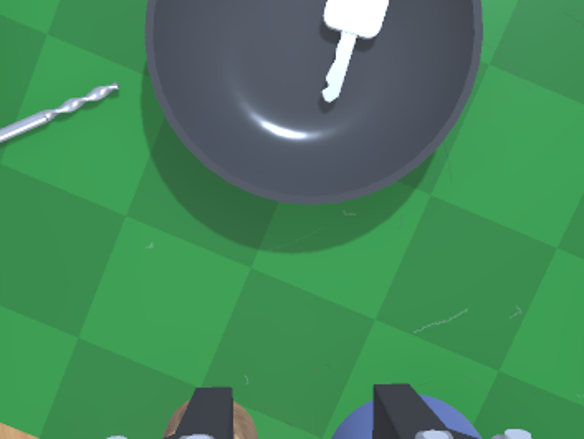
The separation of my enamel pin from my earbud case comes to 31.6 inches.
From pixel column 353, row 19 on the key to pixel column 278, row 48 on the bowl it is 1.2 inches.
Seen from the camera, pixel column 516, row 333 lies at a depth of 10.6 inches.
